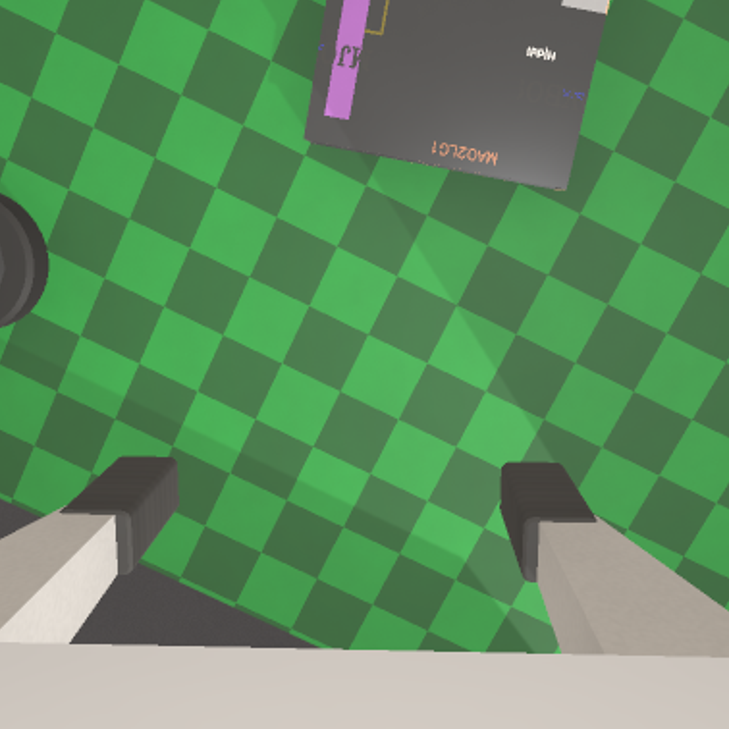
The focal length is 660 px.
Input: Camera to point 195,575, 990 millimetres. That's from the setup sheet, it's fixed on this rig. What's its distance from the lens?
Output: 990 millimetres
